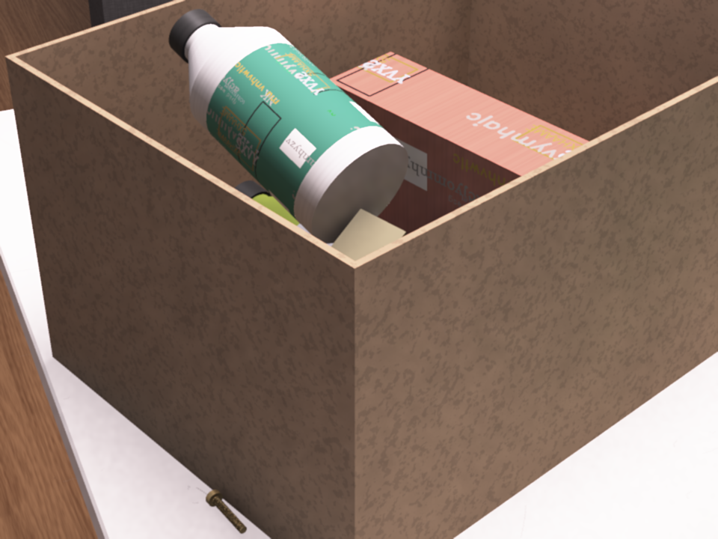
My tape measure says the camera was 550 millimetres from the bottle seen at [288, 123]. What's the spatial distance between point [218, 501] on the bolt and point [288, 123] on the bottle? 172 millimetres.
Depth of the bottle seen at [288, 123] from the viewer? 550 millimetres.
